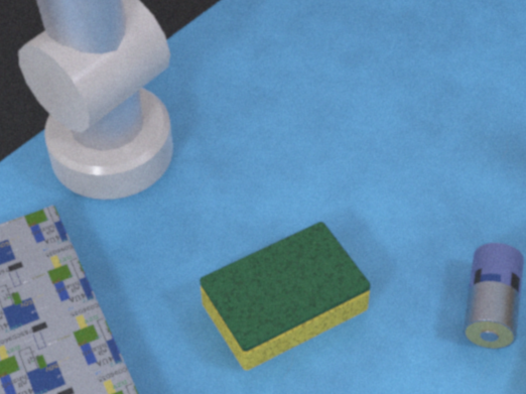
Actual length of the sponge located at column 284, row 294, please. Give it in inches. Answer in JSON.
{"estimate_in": 3.8}
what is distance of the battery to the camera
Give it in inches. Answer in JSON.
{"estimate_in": 27.2}
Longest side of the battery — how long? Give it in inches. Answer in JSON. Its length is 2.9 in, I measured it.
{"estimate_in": 2.9}
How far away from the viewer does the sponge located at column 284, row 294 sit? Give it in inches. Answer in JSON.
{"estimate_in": 29.5}
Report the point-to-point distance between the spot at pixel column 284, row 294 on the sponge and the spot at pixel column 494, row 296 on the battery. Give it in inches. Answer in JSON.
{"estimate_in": 5.6}
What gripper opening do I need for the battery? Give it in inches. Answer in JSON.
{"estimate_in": 1.4}
